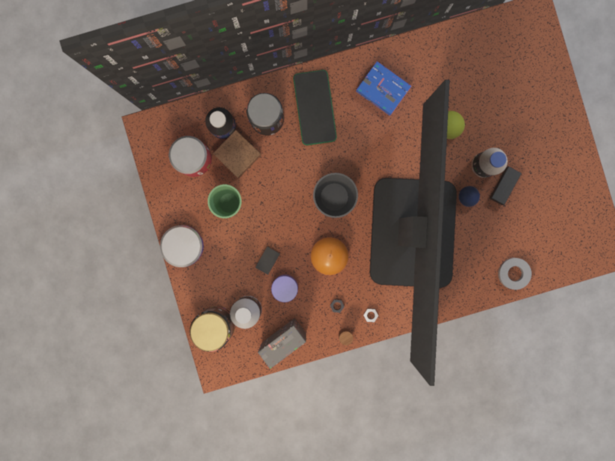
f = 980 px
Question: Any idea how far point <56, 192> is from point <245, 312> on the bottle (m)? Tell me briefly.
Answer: Somewhere around 1.13 m.

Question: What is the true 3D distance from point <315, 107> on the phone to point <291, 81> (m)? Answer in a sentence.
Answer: That's roughly 0.07 m.

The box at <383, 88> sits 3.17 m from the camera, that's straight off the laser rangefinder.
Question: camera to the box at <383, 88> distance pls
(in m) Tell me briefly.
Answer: From what you told me, 3.17 m.

